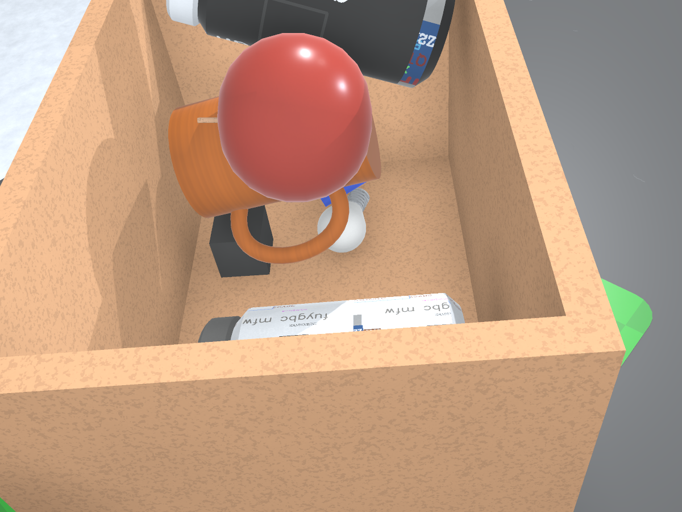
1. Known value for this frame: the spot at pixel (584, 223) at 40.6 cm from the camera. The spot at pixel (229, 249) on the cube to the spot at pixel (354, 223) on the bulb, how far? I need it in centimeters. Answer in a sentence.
As the crow flies, the spot at pixel (229, 249) on the cube to the spot at pixel (354, 223) on the bulb is 7.1 cm.
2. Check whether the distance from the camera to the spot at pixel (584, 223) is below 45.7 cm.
Yes
